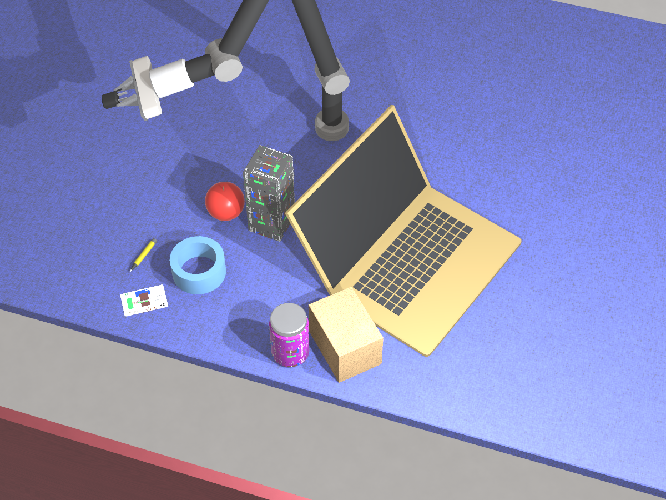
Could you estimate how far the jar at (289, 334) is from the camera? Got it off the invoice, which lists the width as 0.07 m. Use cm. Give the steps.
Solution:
Physical size: about 7.0 cm (your figure)
Edge pixels: (270, 335), (308, 334)
Size in the image = sqrt((308 - 270)^2 + (335 - 334)^2) = 38 px
Focal length: about 1180 px
Depth = focal length * physical size / size in the image = 1180 * 7.0 / 38 = 217.4 cm
